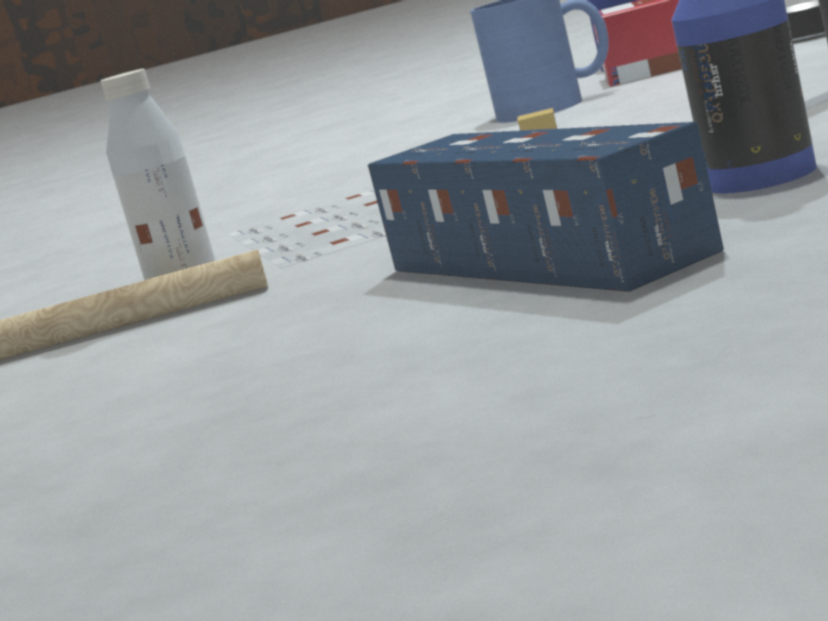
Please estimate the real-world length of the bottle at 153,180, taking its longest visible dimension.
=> 134 mm
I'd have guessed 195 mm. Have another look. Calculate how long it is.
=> 134 mm
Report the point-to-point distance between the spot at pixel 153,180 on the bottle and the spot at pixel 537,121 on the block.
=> 433 mm
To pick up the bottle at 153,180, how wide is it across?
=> 50 mm
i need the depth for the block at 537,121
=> 1352 mm
